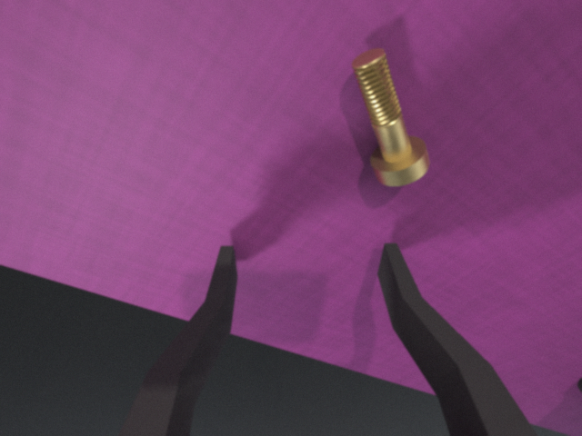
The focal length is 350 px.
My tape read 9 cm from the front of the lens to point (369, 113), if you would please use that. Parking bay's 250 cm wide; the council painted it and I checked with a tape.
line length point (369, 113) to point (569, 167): 8 cm
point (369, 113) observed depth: 9 cm
